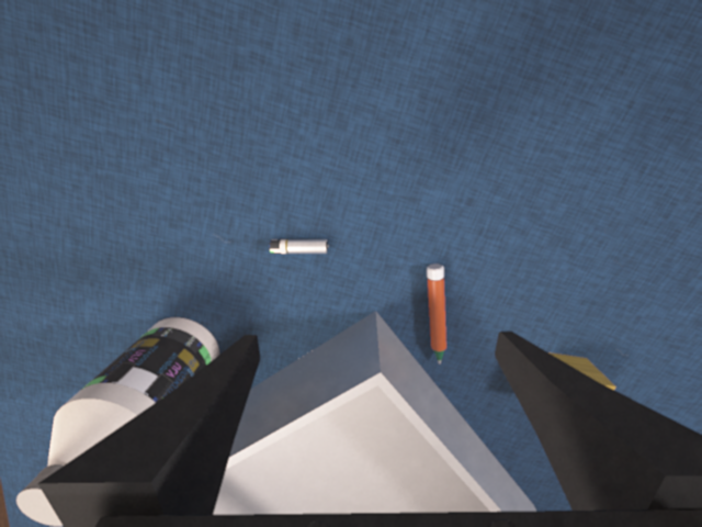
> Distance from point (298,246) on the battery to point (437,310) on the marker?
12.1 cm
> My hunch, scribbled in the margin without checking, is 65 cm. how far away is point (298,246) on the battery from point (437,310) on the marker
12.1 cm
